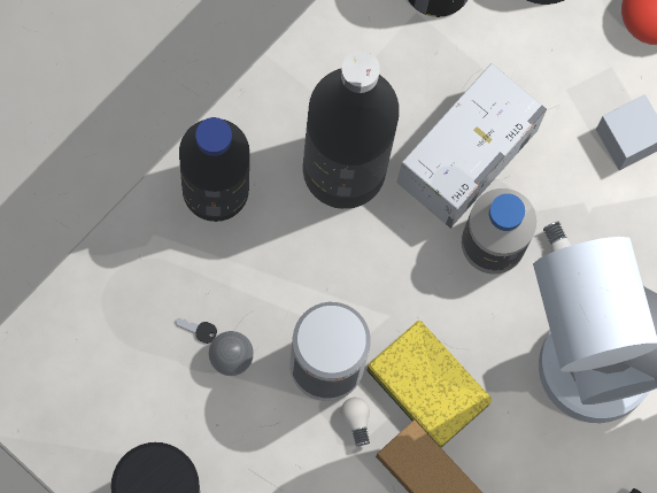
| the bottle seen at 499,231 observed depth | 2.1 metres |
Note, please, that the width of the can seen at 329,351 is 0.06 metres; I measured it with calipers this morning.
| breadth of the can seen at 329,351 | 0.06 metres |
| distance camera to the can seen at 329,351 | 1.93 metres |
